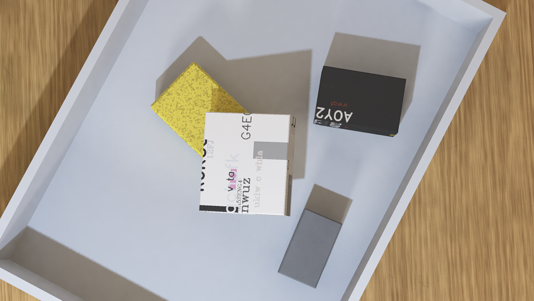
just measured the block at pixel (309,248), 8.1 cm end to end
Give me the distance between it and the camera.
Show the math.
Actual span ≈ 8.1 cm (as stated)
Edges: (296, 280), (323, 215)
Span in pixels = √((323 - 296)² + (280 - 215)²) = 70 px
Focal length ≈ 1080 px
Depth = focal length × actual span / span in pixels = 1080 × 8.1 / 70 = 125.0 cm
